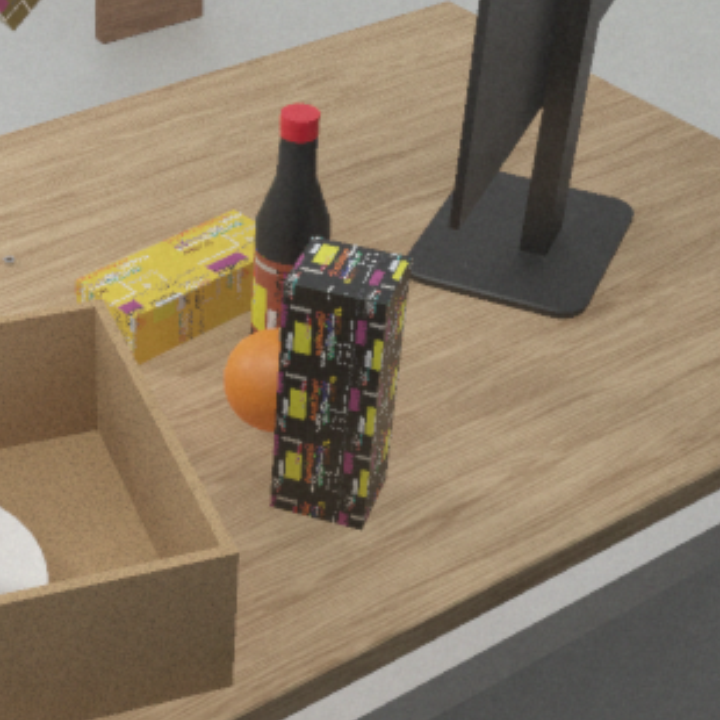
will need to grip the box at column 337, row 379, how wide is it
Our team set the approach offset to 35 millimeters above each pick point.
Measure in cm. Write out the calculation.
Distance from the camera ≈ 115.1 cm
Edge pixels: (280, 376), (395, 390)
Apparent span = sqrt((395 - 280)^2 + (390 - 376)^2) = 116 px
Focal length ≈ 1630 px
True span = distance from the camera * apparent span / focal length = 115.1 * 116 / 1630 = 8.2 cm
